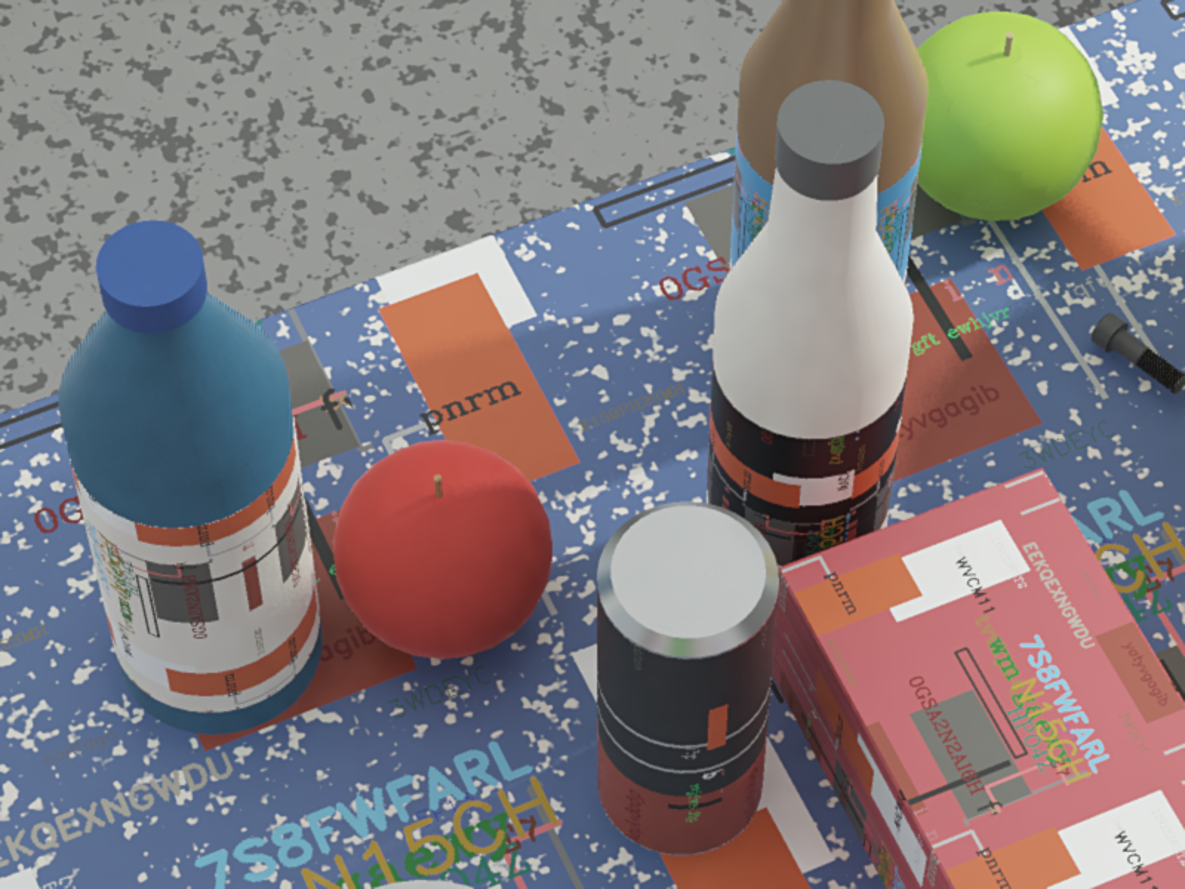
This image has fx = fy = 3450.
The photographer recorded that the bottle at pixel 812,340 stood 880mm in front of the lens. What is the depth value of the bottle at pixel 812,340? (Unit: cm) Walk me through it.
Depth = 88.0 cm (as stated)
There's nothing to calculate: the depth is 88.0 cm.
